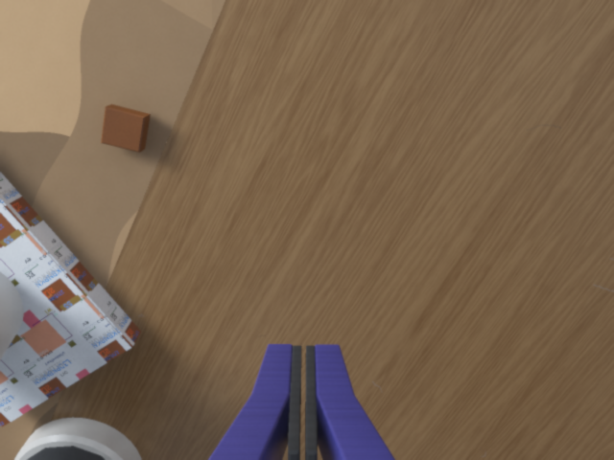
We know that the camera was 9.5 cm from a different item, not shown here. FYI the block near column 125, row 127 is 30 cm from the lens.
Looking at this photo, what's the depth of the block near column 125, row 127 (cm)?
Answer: 30 cm
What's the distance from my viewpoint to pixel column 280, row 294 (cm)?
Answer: 34.8 cm
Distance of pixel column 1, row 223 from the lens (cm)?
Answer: 31.4 cm
